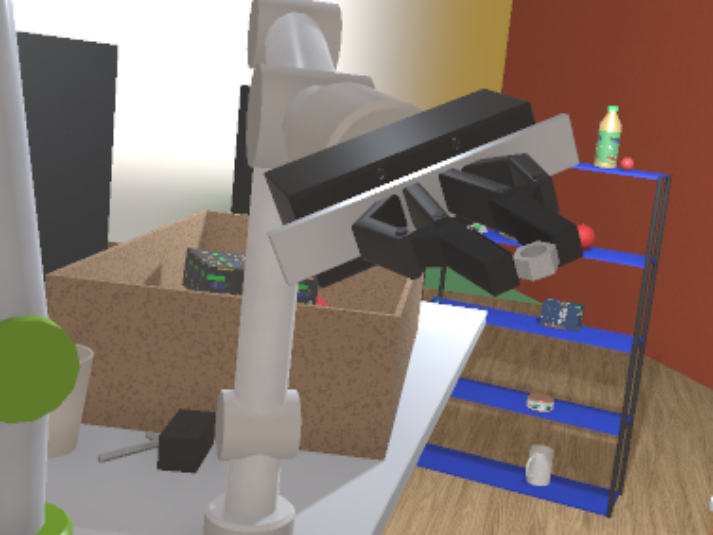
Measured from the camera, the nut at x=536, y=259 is 28.1cm away.
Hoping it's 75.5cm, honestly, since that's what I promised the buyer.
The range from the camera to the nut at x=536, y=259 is 28.1cm.
